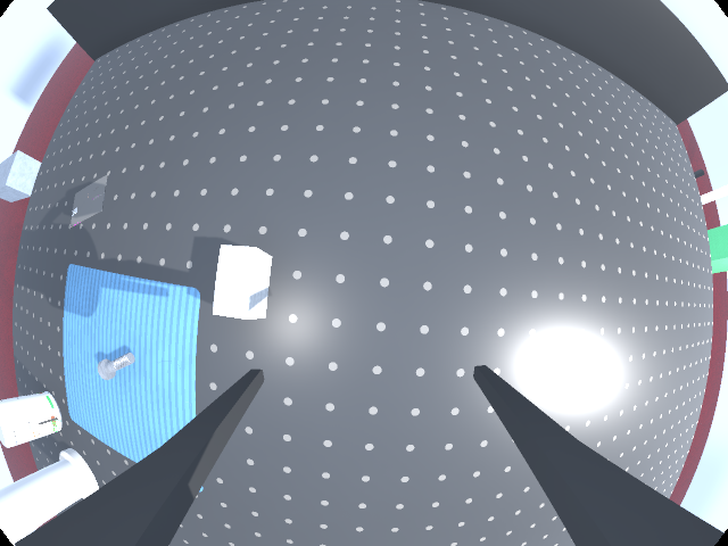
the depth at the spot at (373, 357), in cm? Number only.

22.2

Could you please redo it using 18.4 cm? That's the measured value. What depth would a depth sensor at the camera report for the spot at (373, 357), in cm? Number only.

18.4

